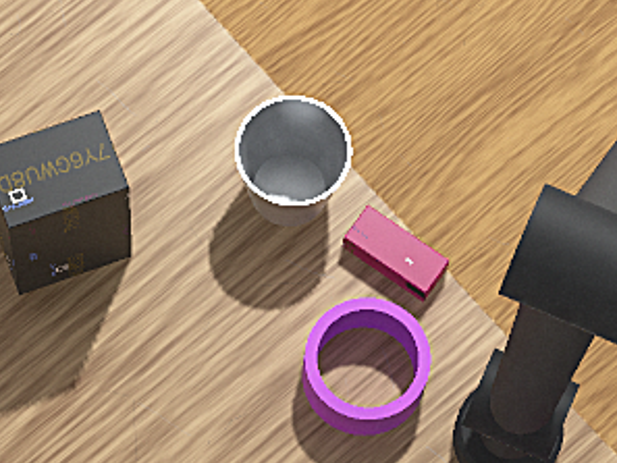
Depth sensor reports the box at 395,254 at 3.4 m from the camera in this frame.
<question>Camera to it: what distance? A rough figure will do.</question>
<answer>3.4 m.</answer>
